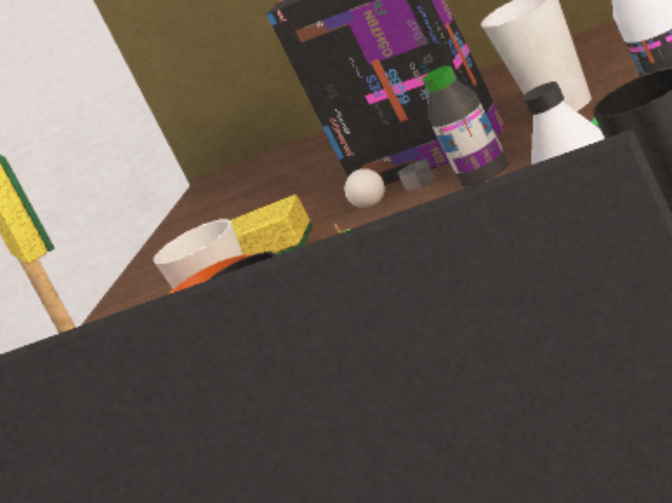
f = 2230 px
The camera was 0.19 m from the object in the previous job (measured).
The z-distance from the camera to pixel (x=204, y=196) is 2.58 m.
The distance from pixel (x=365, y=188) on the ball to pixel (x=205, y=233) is 0.21 m.
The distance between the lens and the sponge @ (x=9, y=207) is 1.73 m.
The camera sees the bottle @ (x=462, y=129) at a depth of 2.13 m.
